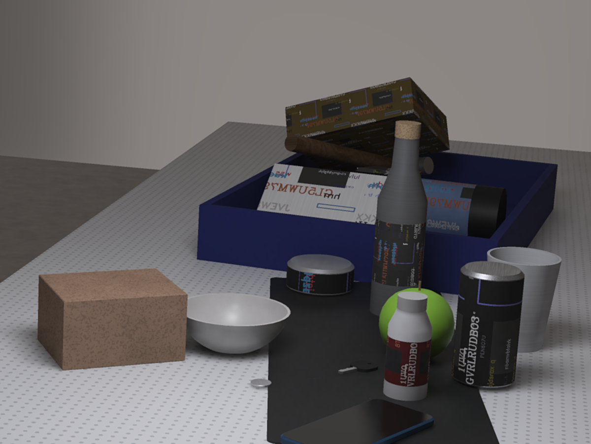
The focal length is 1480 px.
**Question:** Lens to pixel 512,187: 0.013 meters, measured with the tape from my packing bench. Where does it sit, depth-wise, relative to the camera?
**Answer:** Roughly 2.43 meters. The 0.013 meters figure must have the wrong number or unit.

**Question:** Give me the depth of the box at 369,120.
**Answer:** 2.18 meters

